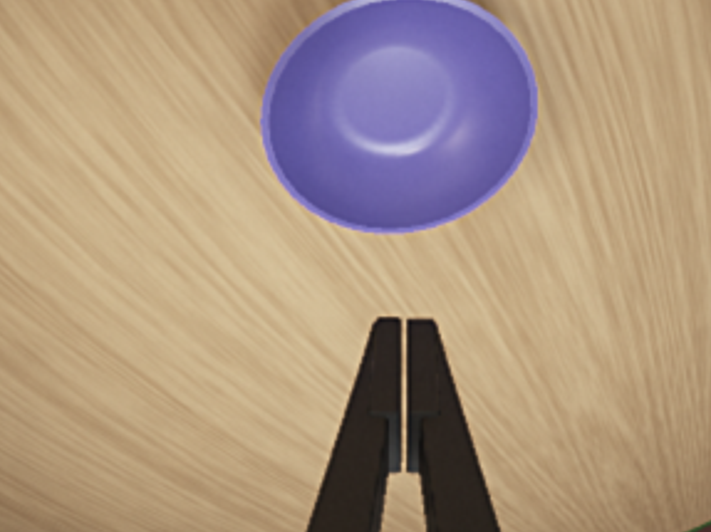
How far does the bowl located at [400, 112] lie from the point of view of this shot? 9.5 inches
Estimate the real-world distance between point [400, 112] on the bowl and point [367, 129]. 0.6 inches
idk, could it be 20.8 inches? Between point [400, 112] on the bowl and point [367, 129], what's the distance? 0.6 inches
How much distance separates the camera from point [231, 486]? 18.2 inches
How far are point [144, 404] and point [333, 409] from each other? 5 inches
